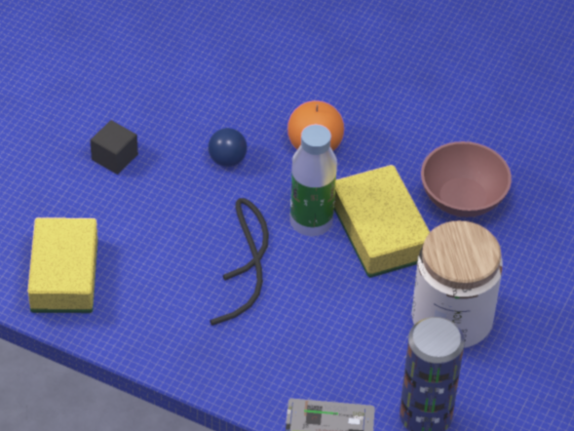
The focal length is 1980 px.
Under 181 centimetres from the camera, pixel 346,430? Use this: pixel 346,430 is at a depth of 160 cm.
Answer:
yes
